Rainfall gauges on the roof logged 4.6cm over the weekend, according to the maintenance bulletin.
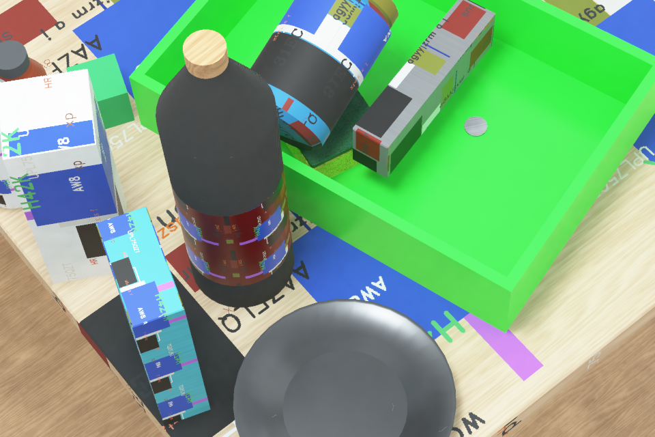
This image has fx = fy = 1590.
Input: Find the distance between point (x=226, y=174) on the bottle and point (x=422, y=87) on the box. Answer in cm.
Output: 25.6cm.
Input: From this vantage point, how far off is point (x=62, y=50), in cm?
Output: 147.5cm.
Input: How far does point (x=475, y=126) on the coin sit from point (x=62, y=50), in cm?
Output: 39cm.
